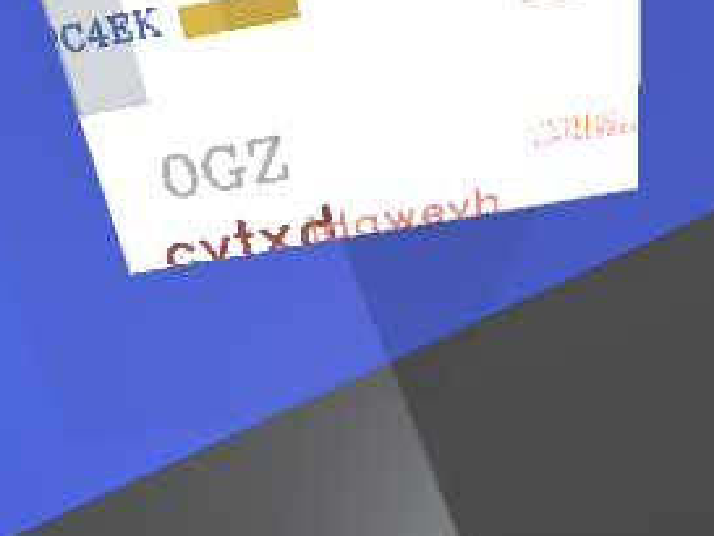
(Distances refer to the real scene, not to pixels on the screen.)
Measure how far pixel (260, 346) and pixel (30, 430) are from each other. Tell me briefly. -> Pixel (260, 346) and pixel (30, 430) are 4.8 centimetres apart.
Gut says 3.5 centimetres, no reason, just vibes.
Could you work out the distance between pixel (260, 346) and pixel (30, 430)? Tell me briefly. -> Going straight from pixel (260, 346) to pixel (30, 430) covers 4.8 centimetres.
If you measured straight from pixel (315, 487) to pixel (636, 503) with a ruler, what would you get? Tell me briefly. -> From pixel (315, 487) to pixel (636, 503) it is 6.5 centimetres.
